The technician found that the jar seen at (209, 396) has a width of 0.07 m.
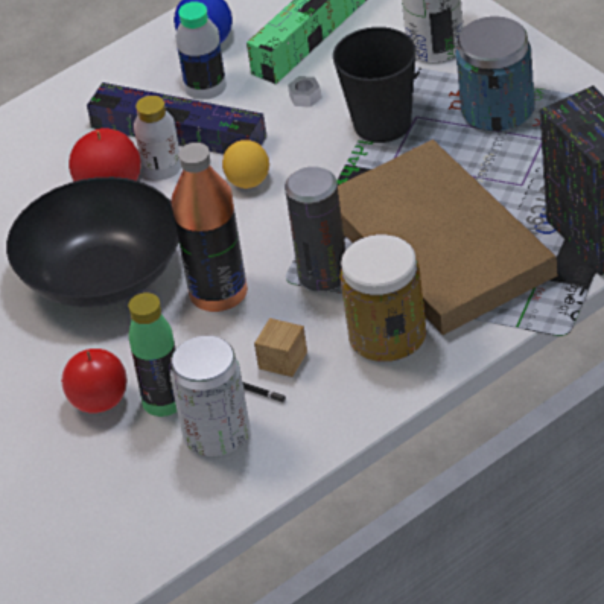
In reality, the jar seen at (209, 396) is 0.07 m wide.
